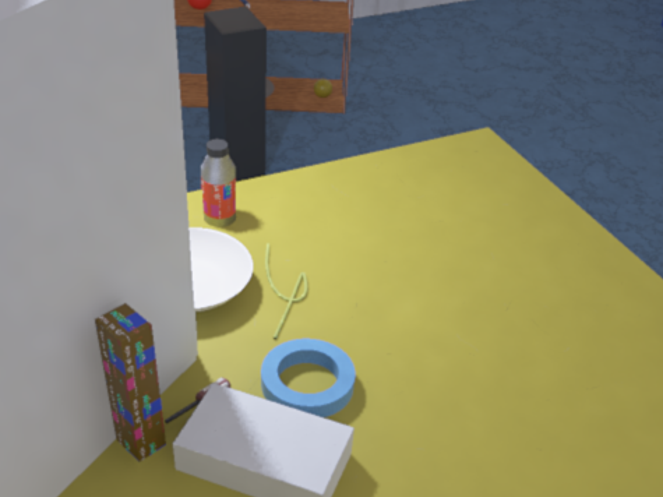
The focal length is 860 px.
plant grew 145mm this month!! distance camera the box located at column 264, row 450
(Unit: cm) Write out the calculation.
Physical size ≈ 10.8 cm
Endpoints: (246, 494), (277, 404)
Size in pixels = √((277 − 246)² + (494 − 404)²) = 95 px
Depth = focal length × physical size / size in pixels = 860 × 10.8 / 95 = 97.8 cm
